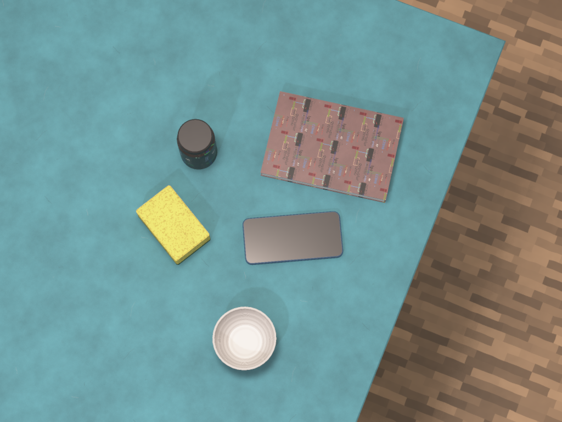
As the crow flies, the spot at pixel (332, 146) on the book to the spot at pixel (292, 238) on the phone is 0.5 feet.
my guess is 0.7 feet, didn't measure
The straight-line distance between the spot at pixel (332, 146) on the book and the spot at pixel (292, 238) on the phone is 0.5 feet.
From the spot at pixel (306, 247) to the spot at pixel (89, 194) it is 1.2 feet.
